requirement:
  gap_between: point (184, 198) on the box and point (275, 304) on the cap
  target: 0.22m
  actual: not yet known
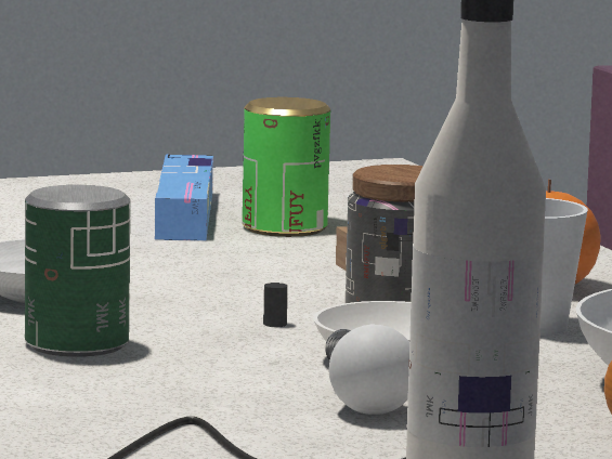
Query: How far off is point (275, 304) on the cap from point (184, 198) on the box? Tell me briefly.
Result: I'd say 0.3m.
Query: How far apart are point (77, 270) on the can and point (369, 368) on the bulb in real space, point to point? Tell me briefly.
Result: Around 0.25m.
